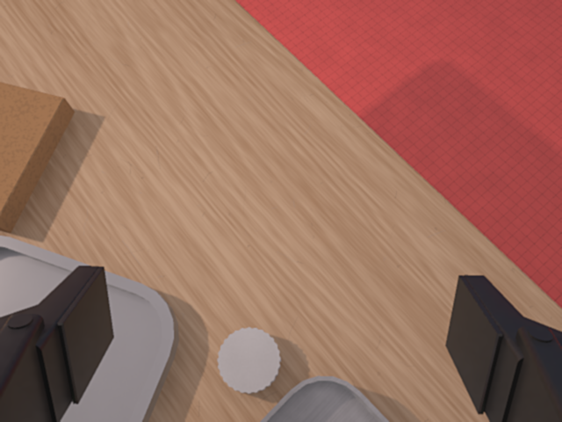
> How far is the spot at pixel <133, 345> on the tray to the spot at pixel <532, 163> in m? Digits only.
1.006
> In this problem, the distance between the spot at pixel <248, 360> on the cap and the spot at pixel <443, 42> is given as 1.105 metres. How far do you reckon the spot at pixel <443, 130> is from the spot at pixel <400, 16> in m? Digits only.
0.346
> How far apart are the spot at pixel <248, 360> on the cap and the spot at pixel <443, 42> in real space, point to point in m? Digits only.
1.105
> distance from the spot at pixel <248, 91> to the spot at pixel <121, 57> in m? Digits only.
0.117
